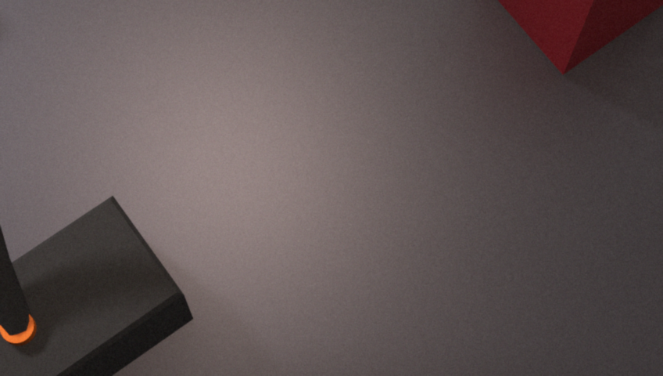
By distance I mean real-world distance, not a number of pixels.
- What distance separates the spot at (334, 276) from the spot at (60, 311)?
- 5 inches.
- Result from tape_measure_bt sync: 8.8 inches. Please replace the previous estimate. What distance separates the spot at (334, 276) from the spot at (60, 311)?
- 8.8 inches.
